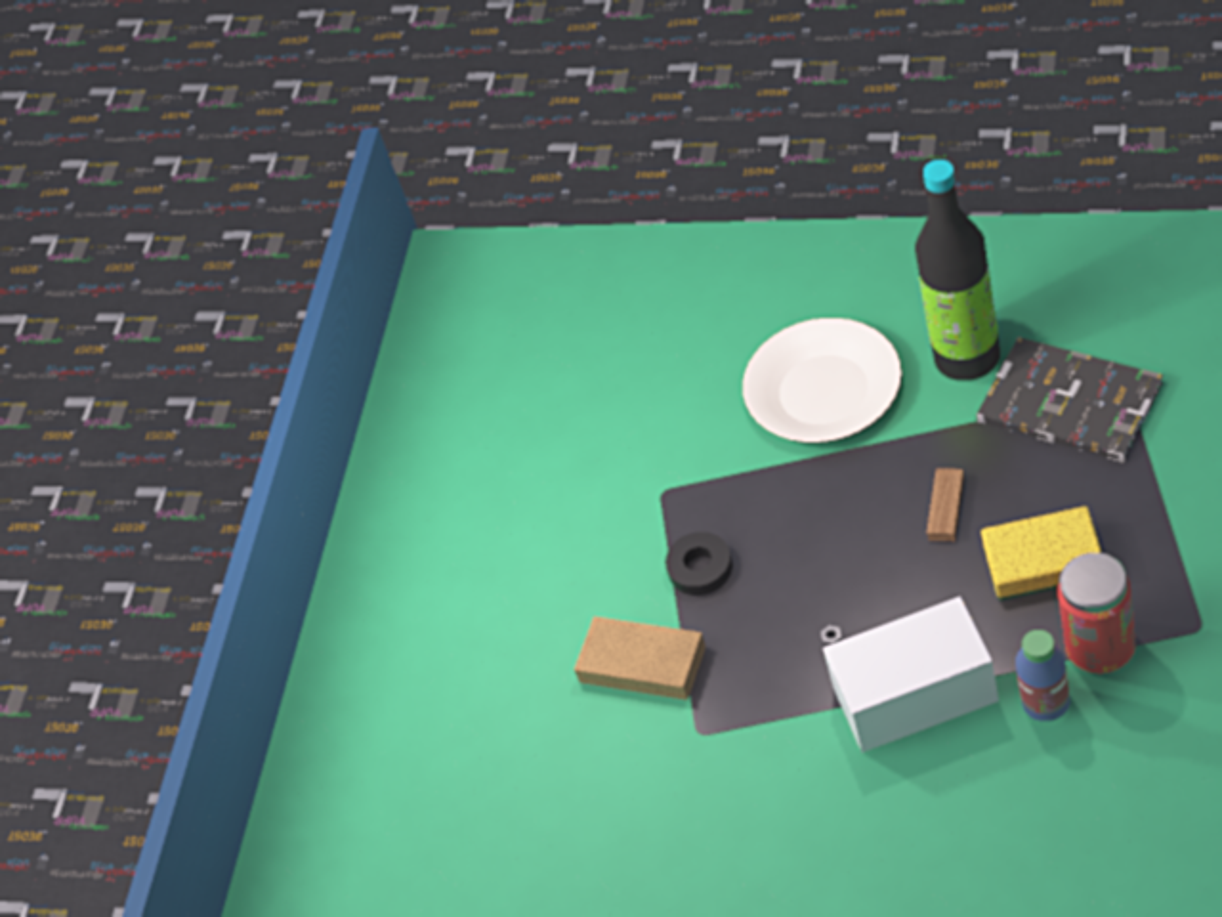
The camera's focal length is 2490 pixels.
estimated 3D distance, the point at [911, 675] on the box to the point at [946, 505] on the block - 0.26 m
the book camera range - 2.73 m
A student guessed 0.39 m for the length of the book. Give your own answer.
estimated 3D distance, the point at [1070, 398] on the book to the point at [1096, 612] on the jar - 0.37 m
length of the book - 0.17 m
